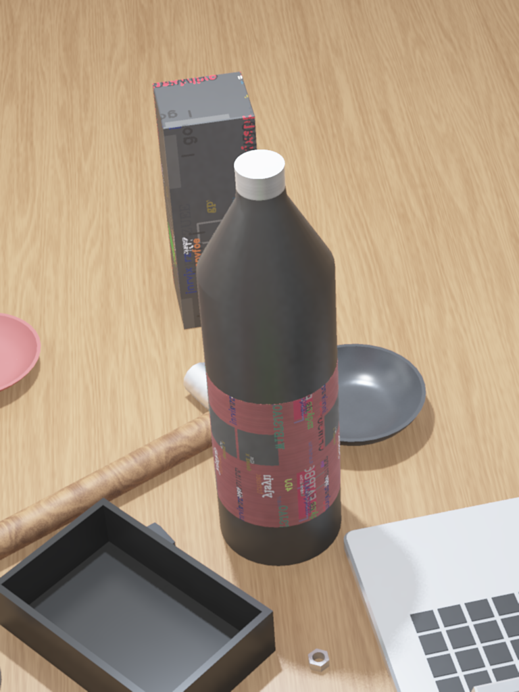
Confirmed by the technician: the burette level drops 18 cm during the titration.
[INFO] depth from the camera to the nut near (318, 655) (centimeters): 109.4
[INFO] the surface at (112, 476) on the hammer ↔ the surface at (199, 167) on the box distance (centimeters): 24.6
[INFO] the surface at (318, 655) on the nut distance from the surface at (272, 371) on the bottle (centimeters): 20
